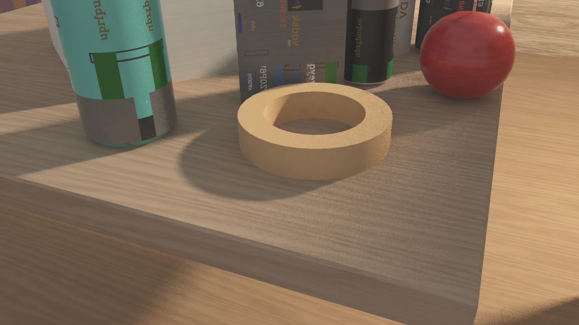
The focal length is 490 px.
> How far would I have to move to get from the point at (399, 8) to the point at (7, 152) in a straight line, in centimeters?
About 39.2 cm.
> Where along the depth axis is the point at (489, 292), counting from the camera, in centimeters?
113.3 cm, roughly.
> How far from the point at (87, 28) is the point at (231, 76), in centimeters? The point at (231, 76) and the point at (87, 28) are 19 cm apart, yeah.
I get 19 cm.
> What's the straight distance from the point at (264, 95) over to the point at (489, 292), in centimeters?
95.6 cm
